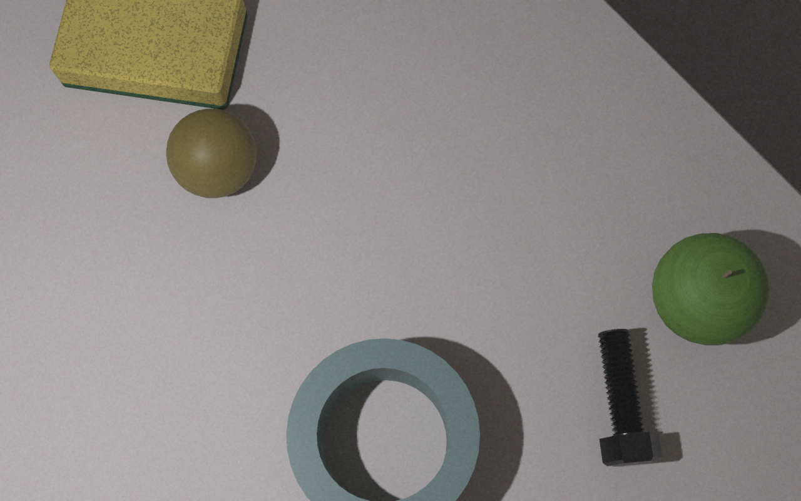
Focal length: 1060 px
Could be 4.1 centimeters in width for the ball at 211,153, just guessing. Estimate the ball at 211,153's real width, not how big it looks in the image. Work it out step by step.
Depth ~ 65.9 cm
Opposite edges: (175, 179), (247, 127)
Size in pixels = sqrt((247 - 175)**2 + (179 - 127)**2) = 89 px
Real size = depth * size in pixels / focal length = 65.9 * 89 / 1060 = 5.5 cm
